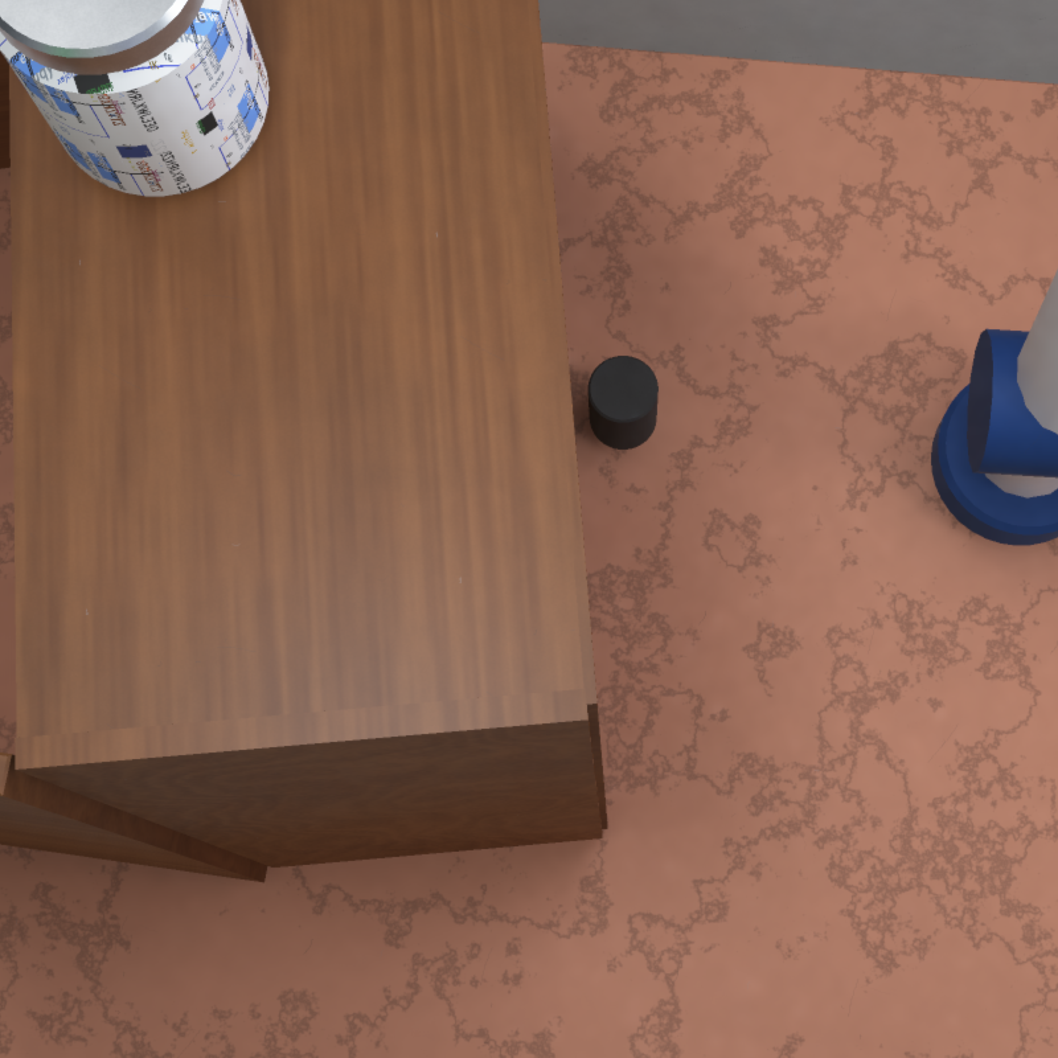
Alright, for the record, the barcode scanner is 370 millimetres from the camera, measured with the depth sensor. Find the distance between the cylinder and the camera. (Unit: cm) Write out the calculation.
True span ≈ 3.9 cm
Endpoints: (589, 402), (656, 402)
Span in the image = 656 − 589 = 67 px
Focal length ≈ 1920 px
Depth = focal length × true span / span in the image = 1920 × 3.9 / 67 = 111.8 cm
